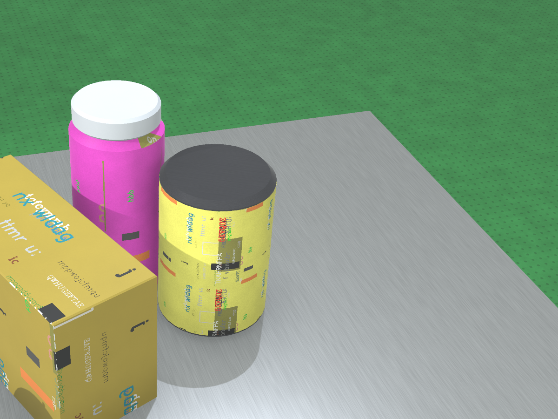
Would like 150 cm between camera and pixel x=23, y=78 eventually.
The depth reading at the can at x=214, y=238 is 55.7 cm.
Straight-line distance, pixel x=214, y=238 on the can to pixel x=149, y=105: 9.2 cm.
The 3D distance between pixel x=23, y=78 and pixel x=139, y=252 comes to 219.9 cm.
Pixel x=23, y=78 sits 266.7 cm from the camera.
